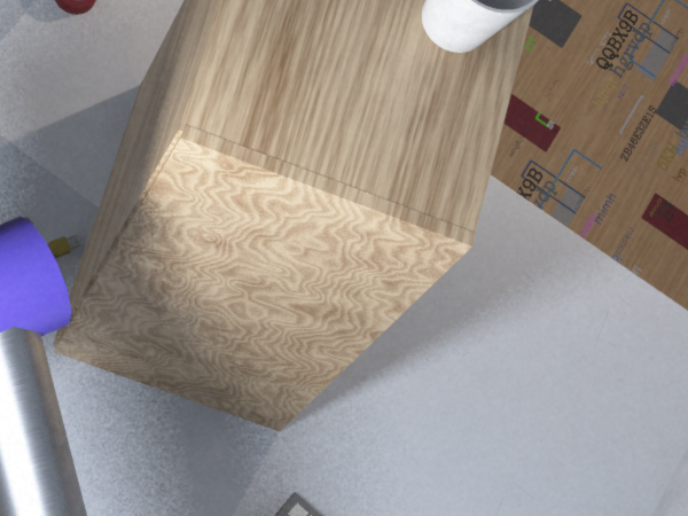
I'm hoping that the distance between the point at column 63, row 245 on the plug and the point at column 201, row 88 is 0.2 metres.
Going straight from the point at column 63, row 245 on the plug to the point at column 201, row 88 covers 0.6 metres.
